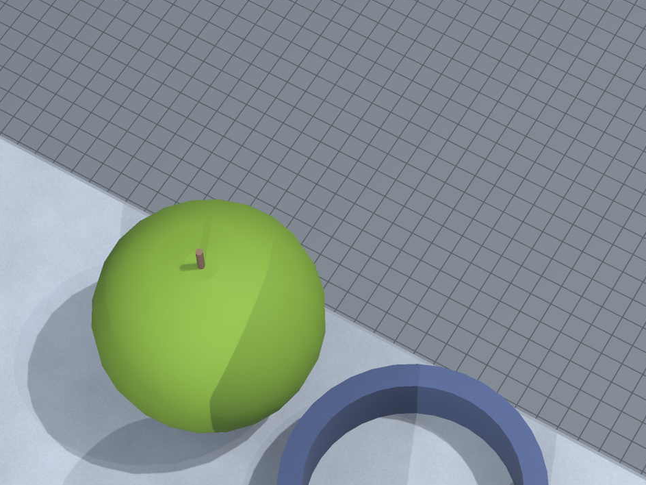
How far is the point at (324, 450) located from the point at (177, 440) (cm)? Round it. Just about 5 centimetres.
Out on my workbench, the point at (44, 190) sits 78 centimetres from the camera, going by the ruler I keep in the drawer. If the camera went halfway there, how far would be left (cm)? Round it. That comes to 39 centimetres.
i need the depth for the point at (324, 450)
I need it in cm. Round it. The depth is 72 centimetres.
